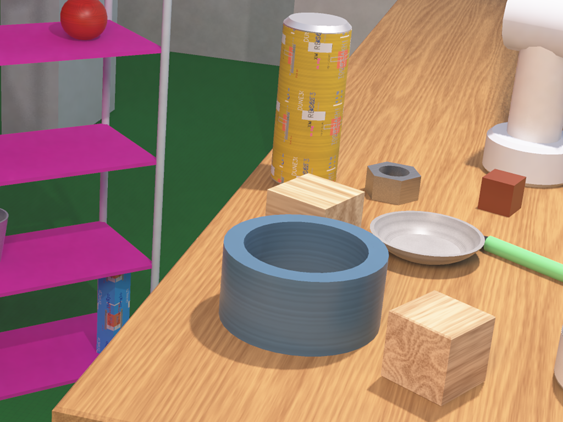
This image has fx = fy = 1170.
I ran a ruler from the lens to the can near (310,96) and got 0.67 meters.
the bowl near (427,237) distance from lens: 0.64 meters
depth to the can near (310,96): 0.67 meters
